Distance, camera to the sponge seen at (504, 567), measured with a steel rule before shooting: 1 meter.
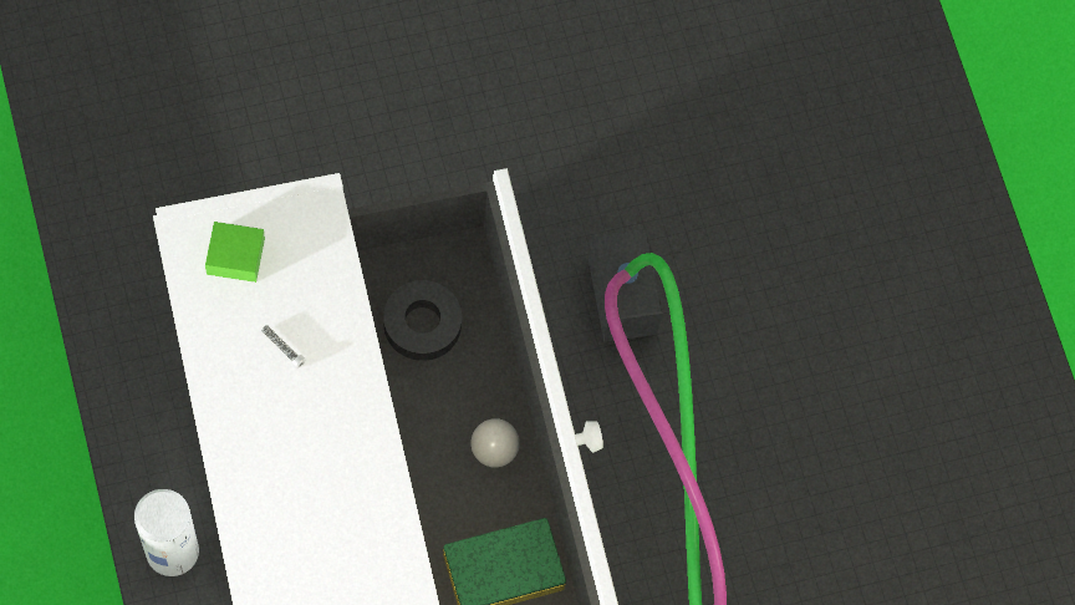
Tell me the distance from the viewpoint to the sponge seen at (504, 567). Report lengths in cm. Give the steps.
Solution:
Depth = 100.0 cm (given)
Answer: 100.0 cm
